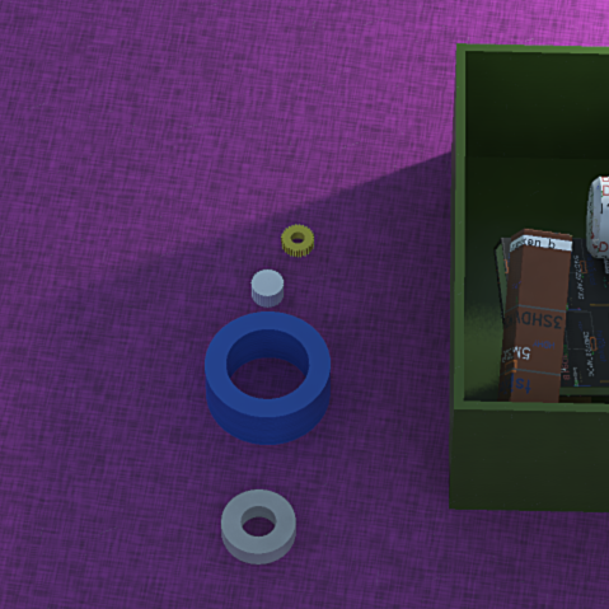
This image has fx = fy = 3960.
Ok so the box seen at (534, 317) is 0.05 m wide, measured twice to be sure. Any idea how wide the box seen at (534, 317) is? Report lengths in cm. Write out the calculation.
Actual size ≈ 5.0 cm (as stated)
There's nothing to calculate: the width is 5.0 cm.
